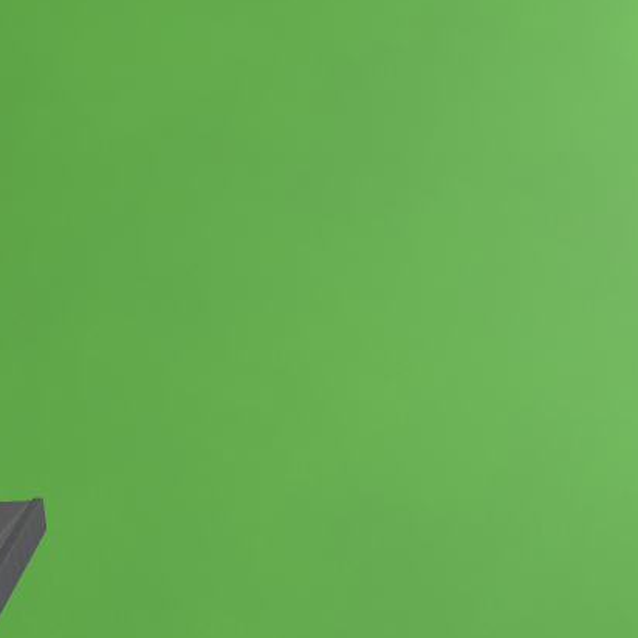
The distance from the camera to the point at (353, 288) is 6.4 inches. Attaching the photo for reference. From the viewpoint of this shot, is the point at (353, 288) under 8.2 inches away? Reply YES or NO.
YES

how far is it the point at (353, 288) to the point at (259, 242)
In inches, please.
about 0.9 inches

